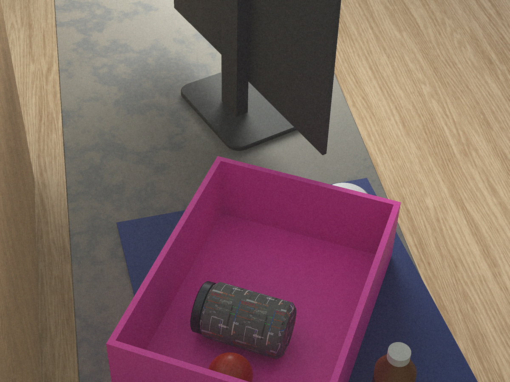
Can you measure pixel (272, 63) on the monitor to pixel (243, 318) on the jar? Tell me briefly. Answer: Roughly 50 cm in a straight line.
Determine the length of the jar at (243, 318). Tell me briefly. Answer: Roughly 15 cm.
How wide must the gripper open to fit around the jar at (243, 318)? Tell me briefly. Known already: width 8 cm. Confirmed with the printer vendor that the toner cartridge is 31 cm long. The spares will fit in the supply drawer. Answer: The stated value is 8 cm.
